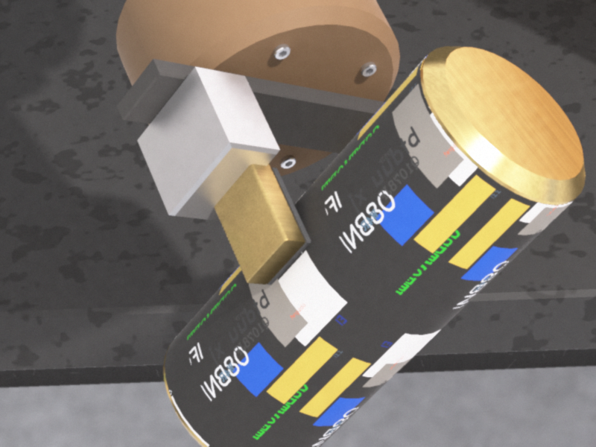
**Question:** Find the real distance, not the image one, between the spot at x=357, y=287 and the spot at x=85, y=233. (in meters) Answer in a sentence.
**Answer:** Between the spot at x=357, y=287 and the spot at x=85, y=233, the distance is 0.25 meters.

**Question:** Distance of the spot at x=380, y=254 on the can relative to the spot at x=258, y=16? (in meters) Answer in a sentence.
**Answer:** The segment joining the spot at x=380, y=254 on the can and the spot at x=258, y=16 has a length of 0.08 meters.

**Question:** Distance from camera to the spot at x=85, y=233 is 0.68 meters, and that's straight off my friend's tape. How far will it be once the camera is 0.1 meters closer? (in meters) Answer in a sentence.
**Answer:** That comes to 0.58 meters.

